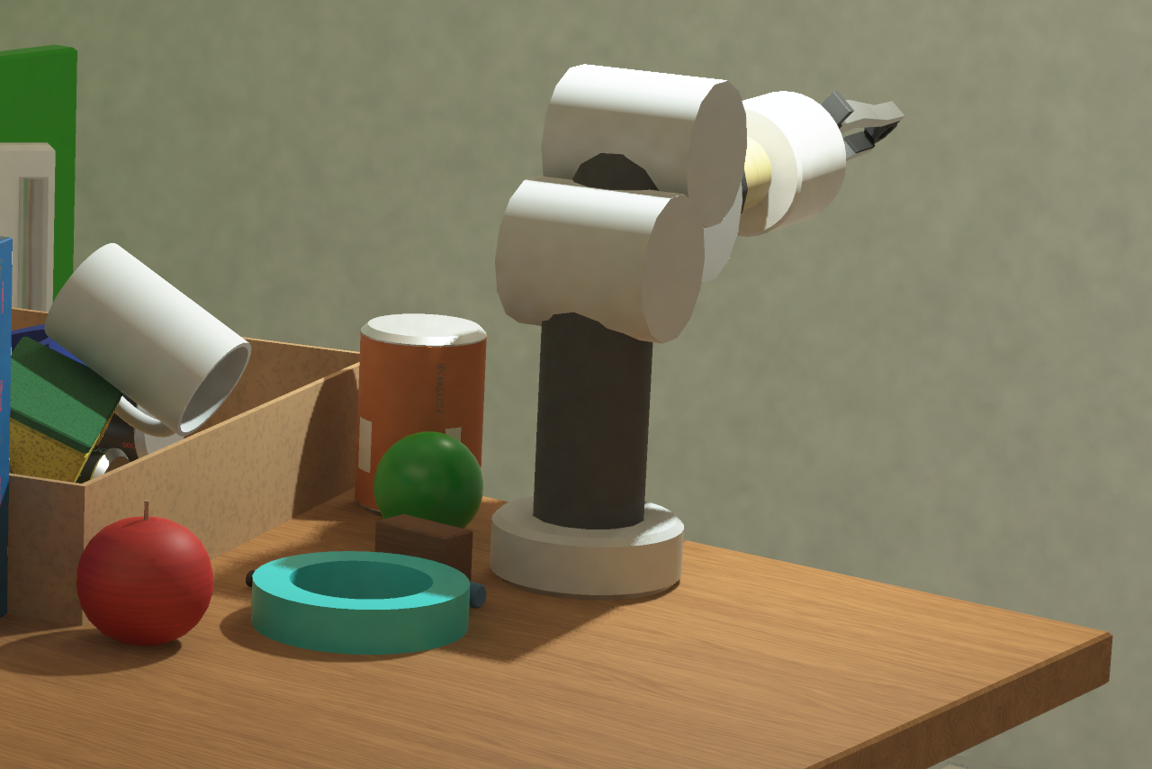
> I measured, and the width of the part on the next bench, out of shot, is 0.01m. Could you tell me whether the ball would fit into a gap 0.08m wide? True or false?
true
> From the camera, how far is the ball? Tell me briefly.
2.19m, roughly.
